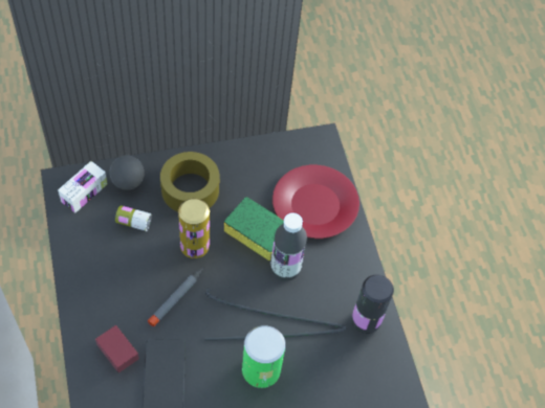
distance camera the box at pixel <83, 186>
Looks like 1.68 metres.

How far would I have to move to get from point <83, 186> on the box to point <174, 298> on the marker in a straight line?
My estimate is 0.29 metres.

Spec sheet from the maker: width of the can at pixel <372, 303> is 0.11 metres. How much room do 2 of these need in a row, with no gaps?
That would be 0.22 metres.

